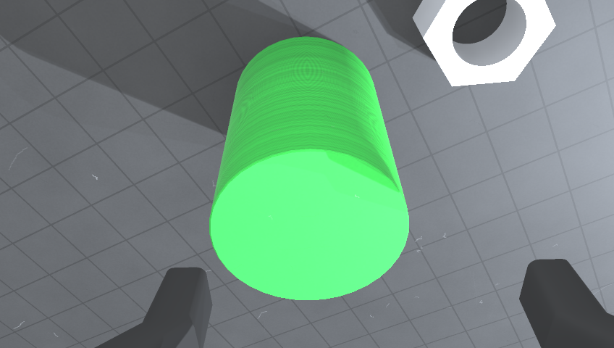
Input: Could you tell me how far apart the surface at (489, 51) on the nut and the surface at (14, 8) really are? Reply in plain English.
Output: The distance from the surface at (489, 51) on the nut to the surface at (14, 8) is 17.4 cm.
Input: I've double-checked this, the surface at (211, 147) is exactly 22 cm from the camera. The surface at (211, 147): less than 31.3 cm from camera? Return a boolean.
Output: True
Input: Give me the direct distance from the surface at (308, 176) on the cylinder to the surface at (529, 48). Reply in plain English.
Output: As the crow flies, the surface at (308, 176) on the cylinder to the surface at (529, 48) is 9.5 cm.
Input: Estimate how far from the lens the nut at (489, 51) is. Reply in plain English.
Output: The nut at (489, 51) has a depth from the camera of 18.6 cm.
